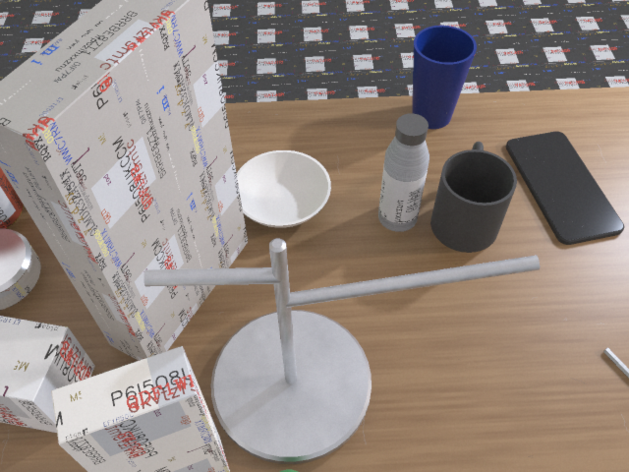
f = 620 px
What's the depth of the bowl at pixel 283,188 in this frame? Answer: The z-distance from the camera to the bowl at pixel 283,188 is 28.3 inches.
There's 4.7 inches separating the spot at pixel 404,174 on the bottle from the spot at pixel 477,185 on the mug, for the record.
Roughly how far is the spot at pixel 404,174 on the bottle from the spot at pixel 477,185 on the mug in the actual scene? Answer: In the real scene, the spot at pixel 404,174 on the bottle and the spot at pixel 477,185 on the mug are separated by 4.7 inches, point to point.
